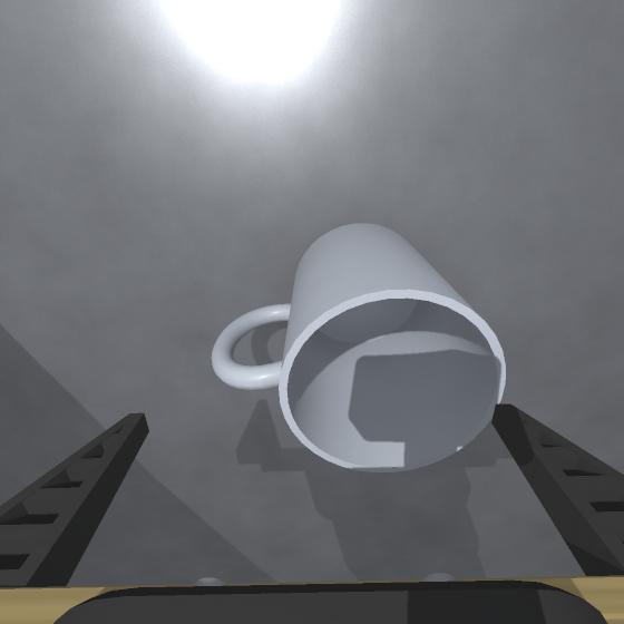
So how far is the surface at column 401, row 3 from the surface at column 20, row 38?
0.179 metres.
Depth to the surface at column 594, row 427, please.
0.266 metres.
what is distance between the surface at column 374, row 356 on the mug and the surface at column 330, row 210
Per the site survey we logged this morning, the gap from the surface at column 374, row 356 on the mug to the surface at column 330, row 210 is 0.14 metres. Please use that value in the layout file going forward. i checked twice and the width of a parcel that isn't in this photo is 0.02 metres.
0.14 metres.
